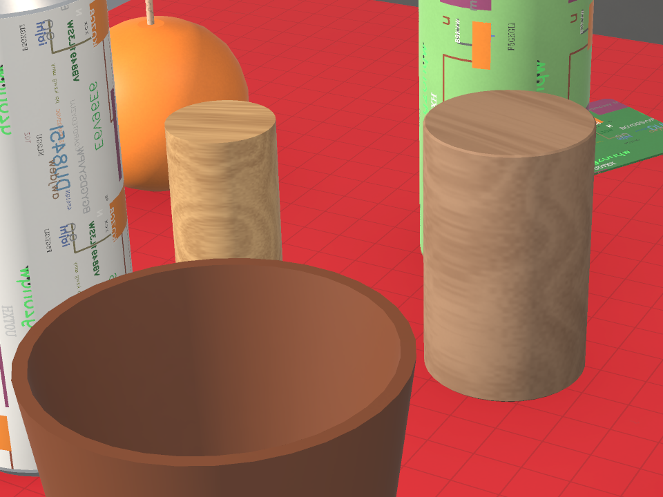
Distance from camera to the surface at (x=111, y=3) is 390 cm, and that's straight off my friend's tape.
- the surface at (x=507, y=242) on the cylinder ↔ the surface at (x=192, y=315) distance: 15 cm
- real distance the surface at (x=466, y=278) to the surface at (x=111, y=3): 344 cm
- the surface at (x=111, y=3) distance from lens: 390 cm
